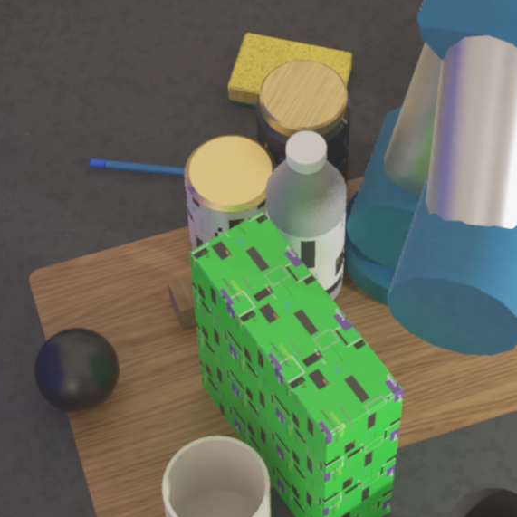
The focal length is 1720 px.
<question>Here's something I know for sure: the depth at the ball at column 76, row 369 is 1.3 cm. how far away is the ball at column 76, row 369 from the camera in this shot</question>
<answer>About 1.317 meters, going by the photo. Is 1.3 cm a typo?</answer>
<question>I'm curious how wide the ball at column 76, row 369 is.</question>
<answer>~0.065 meters</answer>
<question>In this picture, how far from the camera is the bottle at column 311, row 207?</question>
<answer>~1.303 meters</answer>
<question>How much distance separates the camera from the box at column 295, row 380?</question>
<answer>~1.152 meters</answer>
